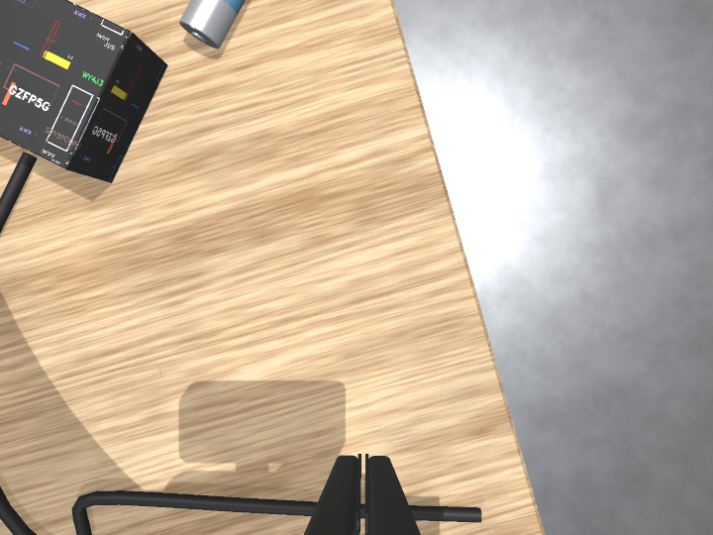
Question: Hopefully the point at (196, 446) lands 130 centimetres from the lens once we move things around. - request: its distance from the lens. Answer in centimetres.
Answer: 26.7 centimetres.

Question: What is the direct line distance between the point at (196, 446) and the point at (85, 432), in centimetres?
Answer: 5.8 centimetres.

